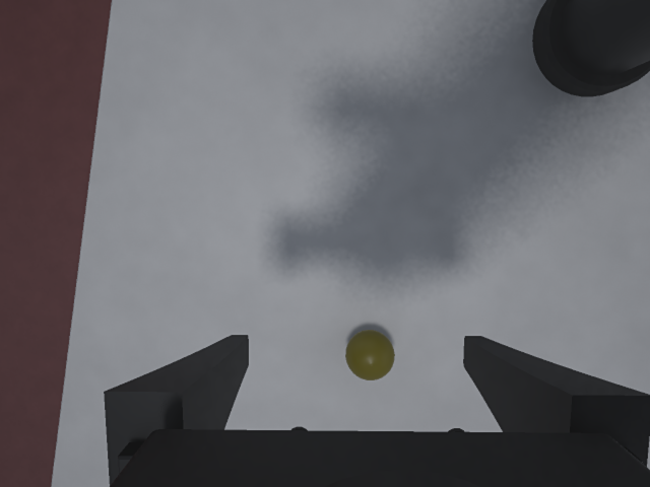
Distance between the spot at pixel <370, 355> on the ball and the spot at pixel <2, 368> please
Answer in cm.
Going straight from the spot at pixel <370, 355> on the ball to the spot at pixel <2, 368> covers 159 centimeters.
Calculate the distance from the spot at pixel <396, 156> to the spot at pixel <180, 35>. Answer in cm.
The vector from the spot at pixel <396, 156> to the spot at pixel <180, 35> has a length of 20 centimeters.
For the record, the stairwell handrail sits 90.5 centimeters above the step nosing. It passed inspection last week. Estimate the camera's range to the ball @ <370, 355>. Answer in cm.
The depth at the ball @ <370, 355> is 30.9 centimeters.
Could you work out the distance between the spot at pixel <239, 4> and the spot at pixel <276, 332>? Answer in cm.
The distance from the spot at pixel <239, 4> to the spot at pixel <276, 332> is 27 centimeters.
